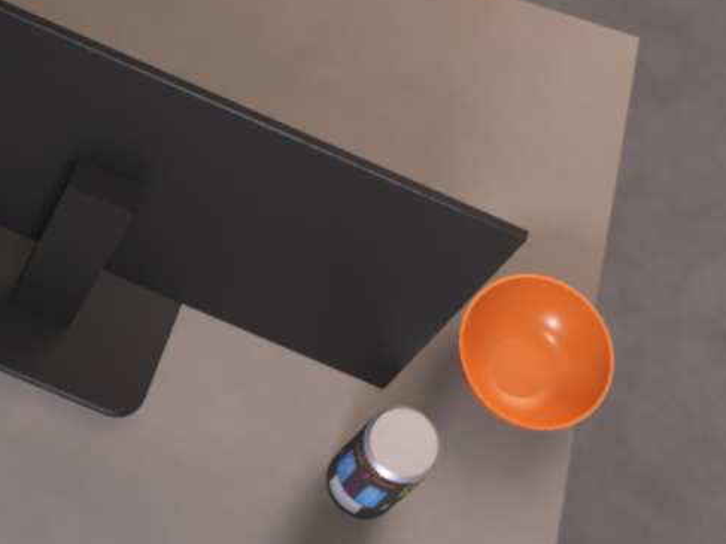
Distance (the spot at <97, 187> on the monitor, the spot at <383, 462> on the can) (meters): 0.35
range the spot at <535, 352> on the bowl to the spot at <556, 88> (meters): 0.27
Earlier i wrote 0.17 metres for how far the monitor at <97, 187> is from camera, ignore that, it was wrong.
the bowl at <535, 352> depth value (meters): 2.42
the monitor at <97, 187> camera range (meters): 2.05
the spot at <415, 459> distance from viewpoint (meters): 2.23
